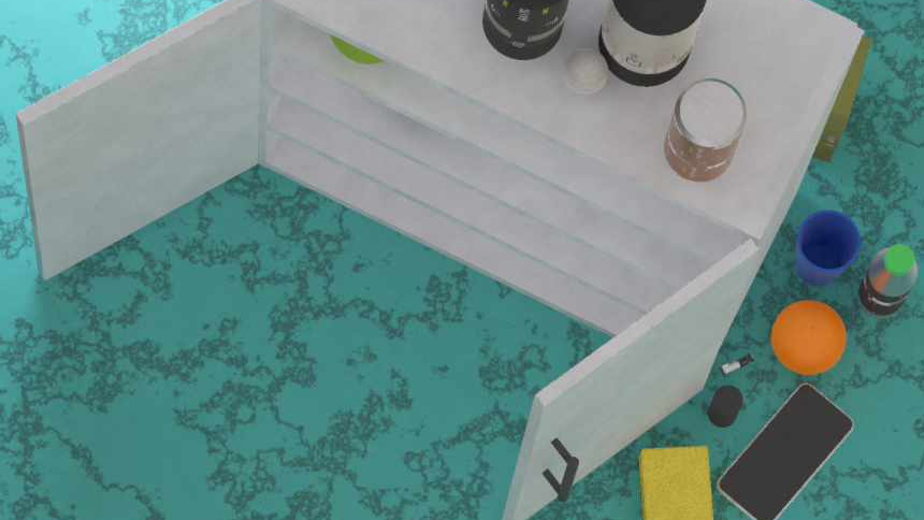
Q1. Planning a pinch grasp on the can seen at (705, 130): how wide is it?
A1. 0.06 meters

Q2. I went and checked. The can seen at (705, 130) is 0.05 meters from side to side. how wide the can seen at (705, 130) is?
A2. 0.05 meters

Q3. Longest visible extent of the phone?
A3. 0.12 meters

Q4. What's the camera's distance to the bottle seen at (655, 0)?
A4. 3.3 meters

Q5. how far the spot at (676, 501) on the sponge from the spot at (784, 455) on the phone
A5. 0.1 meters

